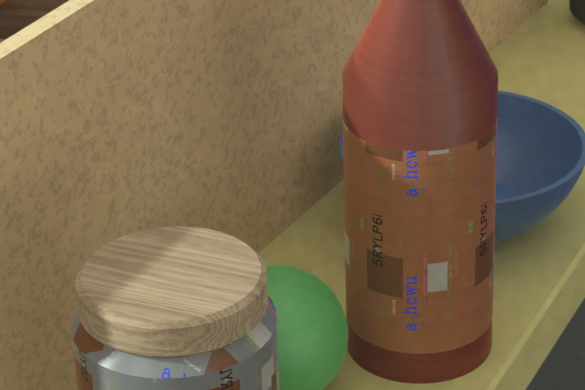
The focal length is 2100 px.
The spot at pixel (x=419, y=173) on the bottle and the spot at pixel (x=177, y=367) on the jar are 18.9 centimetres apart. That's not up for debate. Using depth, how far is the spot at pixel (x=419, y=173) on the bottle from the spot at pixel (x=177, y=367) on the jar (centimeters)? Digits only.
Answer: 18.9
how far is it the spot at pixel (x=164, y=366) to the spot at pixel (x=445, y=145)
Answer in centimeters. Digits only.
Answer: 20
